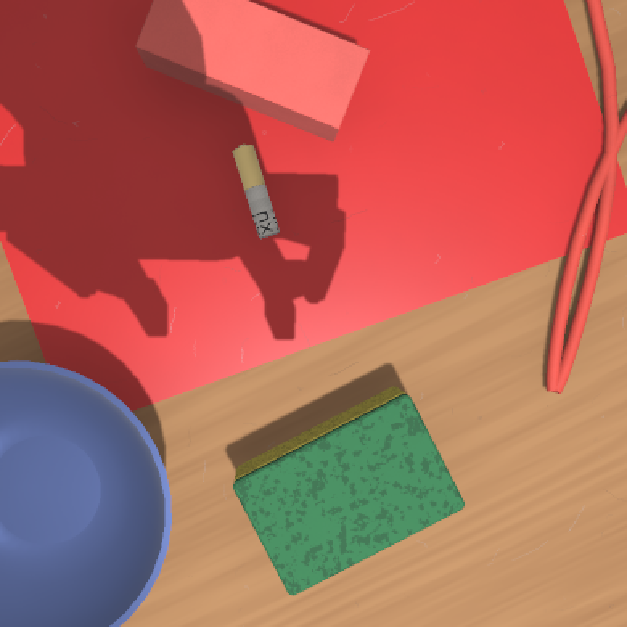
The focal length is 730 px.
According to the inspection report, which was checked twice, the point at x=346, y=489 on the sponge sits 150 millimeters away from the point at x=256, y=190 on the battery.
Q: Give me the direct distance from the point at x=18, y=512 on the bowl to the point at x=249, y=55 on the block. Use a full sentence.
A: The distance from the point at x=18, y=512 on the bowl to the point at x=249, y=55 on the block is 251 millimeters.
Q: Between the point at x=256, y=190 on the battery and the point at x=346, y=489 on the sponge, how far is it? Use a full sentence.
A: The segment joining the point at x=346, y=489 on the sponge and the point at x=256, y=190 on the battery has a length of 150 millimeters.
